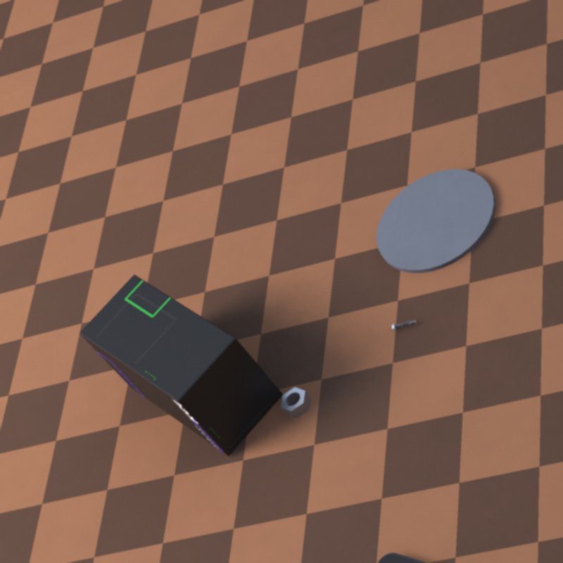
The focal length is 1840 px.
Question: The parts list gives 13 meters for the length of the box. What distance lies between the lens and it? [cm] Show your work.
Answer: 13 meters can't be right, so I'll go by the picture.
Actual span ~ 15.6 cm
Edge pixels: (104, 306), (262, 418)
Span in the image = sqrt((262 - 104)**2 + (418 - 306)**2) = 194 px
Distance = focal length * actual span / span in the image = 1840 * 15.6 / 194 = 148.0 cm
